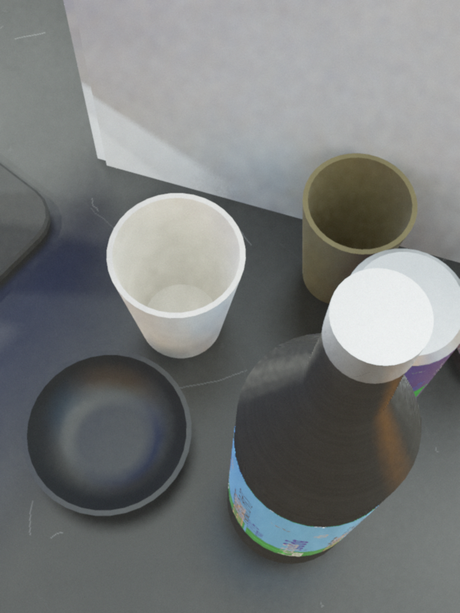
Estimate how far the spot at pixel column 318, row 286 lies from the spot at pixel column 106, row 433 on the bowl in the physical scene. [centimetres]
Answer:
roughly 16.3 cm
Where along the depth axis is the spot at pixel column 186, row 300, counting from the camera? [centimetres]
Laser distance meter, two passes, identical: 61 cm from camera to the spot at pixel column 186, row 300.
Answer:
61 cm
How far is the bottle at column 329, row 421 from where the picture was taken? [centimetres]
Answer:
roughly 32.1 cm
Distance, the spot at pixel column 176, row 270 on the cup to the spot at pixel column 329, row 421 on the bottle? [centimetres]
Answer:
roughly 29.4 cm
